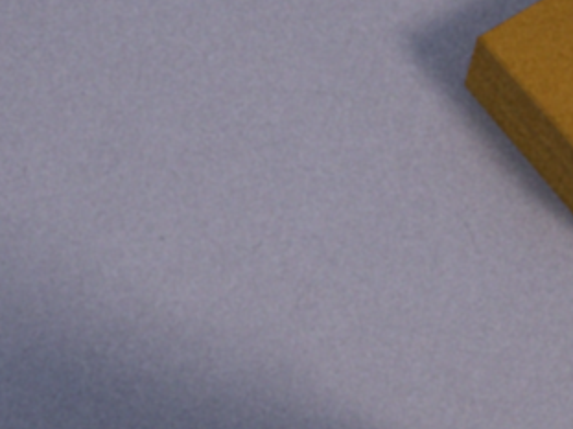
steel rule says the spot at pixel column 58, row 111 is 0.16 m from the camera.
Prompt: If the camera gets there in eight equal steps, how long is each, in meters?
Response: 0.02 m

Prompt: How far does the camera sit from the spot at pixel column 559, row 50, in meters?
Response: Approximately 0.139 m

